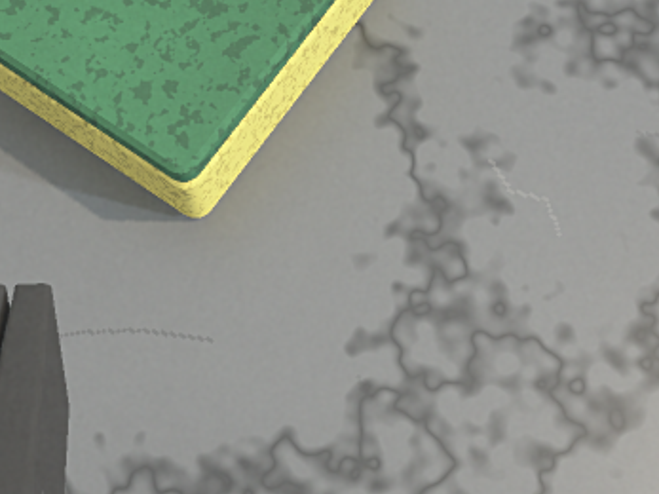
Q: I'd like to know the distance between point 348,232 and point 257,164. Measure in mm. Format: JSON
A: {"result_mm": 22}
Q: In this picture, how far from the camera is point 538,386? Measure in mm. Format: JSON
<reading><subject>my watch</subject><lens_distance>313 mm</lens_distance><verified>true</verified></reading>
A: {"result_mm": 195}
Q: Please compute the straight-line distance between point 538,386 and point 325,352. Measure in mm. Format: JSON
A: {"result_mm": 38}
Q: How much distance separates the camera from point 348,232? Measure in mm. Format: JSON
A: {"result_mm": 204}
